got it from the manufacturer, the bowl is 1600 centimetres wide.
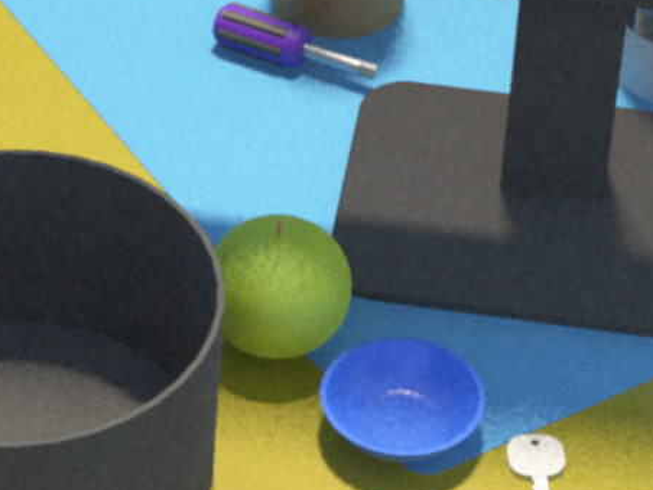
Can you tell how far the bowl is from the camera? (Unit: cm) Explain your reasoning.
1600 centimetres can't be right, so I'll go by the picture.
Real span ~ 8.0 cm
Endpoints: (321, 398), (484, 398)
Apparent span = 484 - 321 = 163 px
Focal length ~ 3310 px
Distance = focal length * real span / apparent span = 3310 * 8.0 / 163 = 162.5 cm
